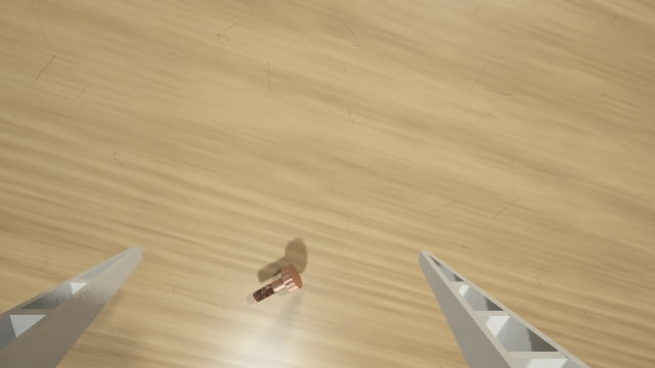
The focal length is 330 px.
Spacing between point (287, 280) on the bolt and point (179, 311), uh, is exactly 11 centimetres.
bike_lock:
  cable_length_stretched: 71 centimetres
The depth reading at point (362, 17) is 23.6 centimetres.
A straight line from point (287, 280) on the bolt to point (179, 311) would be 11 centimetres long.
